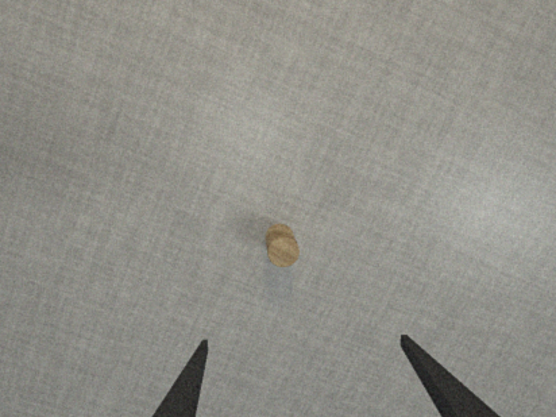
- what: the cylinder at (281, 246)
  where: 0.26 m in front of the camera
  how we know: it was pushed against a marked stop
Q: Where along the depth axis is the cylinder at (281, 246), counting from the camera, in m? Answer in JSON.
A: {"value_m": 0.26}
